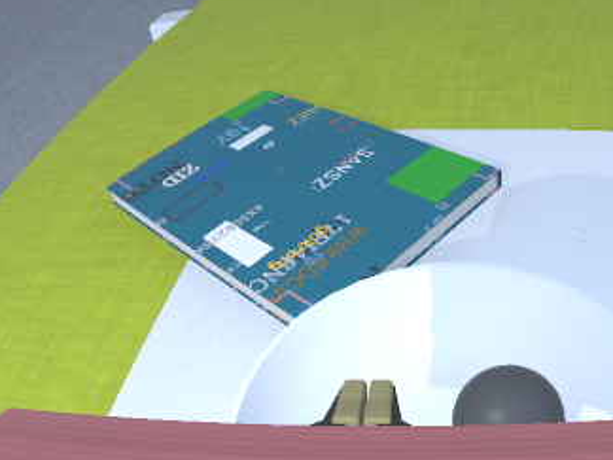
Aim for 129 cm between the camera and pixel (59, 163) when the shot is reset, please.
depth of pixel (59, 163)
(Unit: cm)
53.6 cm
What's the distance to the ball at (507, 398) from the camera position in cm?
20.5 cm
